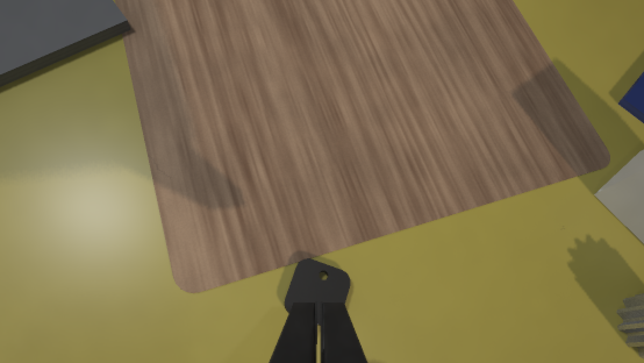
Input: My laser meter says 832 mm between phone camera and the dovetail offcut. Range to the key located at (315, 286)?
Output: 182 mm from the camera.
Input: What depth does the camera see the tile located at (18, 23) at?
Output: About 208 mm.
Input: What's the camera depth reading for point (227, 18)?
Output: It's roughly 234 mm from the lens.
